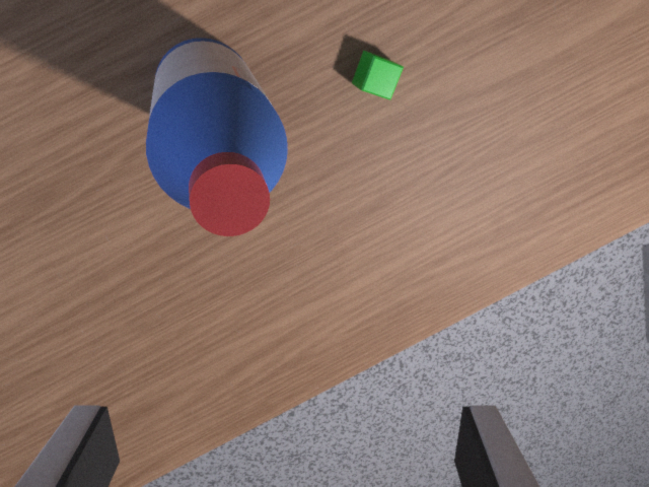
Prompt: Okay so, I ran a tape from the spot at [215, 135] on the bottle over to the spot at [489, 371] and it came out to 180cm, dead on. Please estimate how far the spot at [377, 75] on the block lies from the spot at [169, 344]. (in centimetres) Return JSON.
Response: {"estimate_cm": 32.7}

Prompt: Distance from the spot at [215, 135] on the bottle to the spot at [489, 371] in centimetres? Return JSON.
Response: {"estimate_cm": 180}

